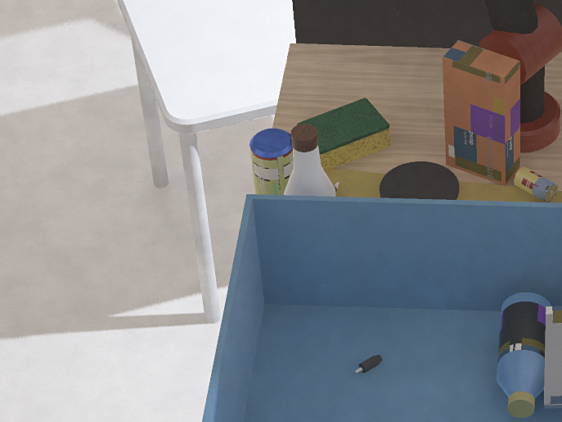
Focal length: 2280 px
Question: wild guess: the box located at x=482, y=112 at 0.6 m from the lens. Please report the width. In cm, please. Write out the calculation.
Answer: Depth ≈ 280.2 cm
Endpoints: (444, 113), (519, 113)
Span in the image = 519 − 444 = 75 px
Actual span = depth × span in the image ÷ focal length = 280.2 × 75 ÷ 2280 = 9.2 cm
